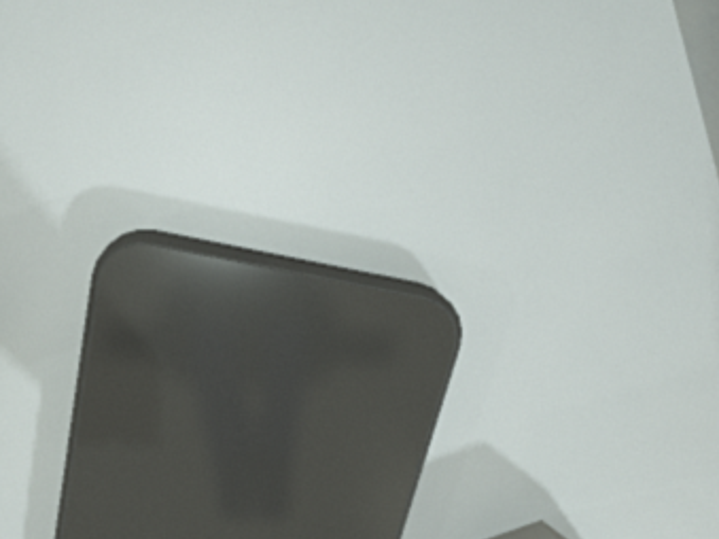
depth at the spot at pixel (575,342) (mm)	164
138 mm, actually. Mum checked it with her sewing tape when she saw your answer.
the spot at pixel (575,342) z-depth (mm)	138
